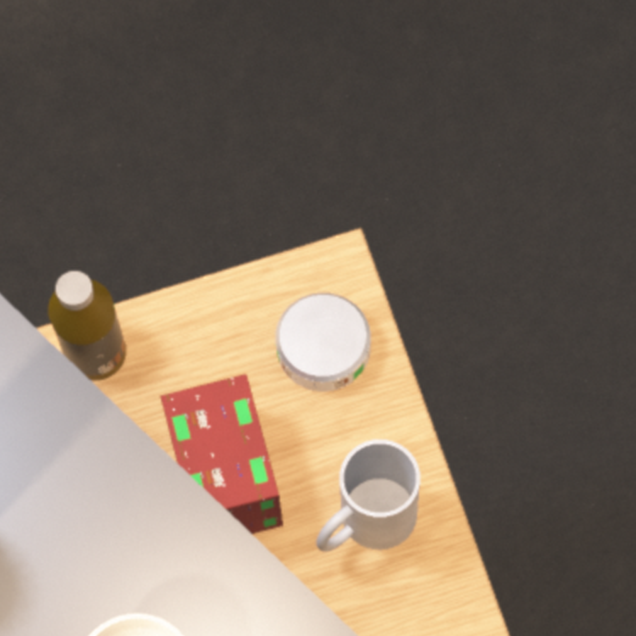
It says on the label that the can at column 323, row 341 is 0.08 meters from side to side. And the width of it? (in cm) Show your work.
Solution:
Real span ≈ 8.0 cm (given)
Answer: 8.0 cm
